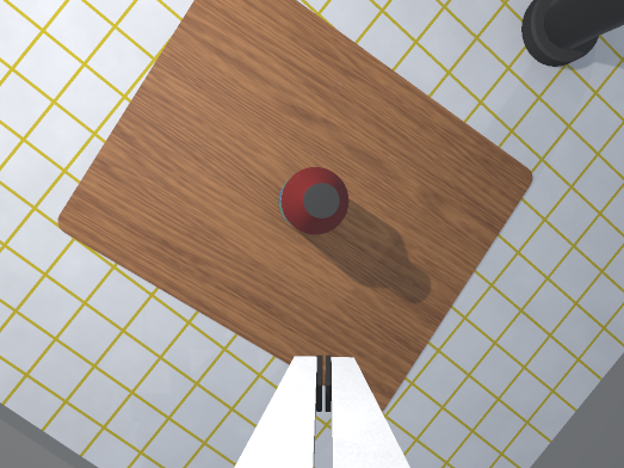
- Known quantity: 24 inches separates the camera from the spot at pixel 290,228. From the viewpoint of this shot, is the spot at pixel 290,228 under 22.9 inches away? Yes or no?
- No.
